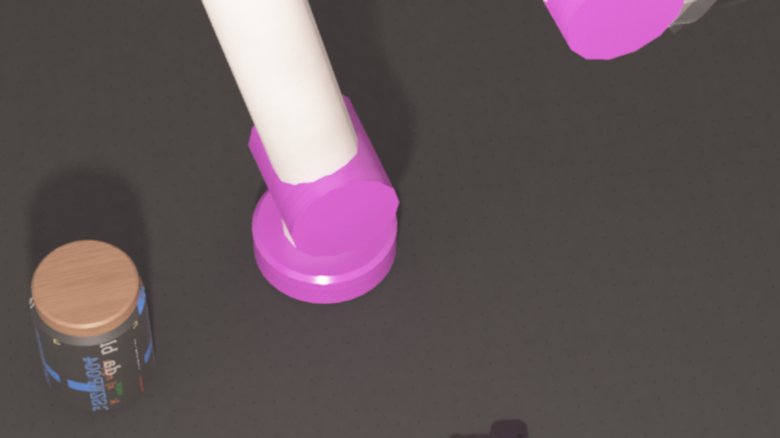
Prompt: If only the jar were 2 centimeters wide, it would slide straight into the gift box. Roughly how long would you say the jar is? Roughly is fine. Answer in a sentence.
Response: Along its longest axis, the jar measures 13 centimeters.

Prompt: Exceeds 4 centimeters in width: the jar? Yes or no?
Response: Yes

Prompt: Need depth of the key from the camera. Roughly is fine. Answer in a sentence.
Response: Along the camera's viewing axis, the key is 176 centimeters out.

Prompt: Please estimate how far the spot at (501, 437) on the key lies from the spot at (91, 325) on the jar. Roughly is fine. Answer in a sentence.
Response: As the crow flies, the spot at (501, 437) on the key to the spot at (91, 325) on the jar is 32 centimeters.

